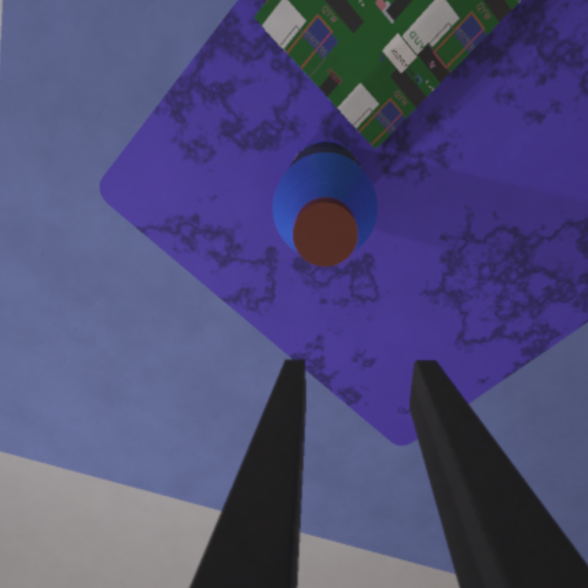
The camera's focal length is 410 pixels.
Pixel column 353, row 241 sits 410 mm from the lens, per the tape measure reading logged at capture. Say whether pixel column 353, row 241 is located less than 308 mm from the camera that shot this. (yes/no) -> No.
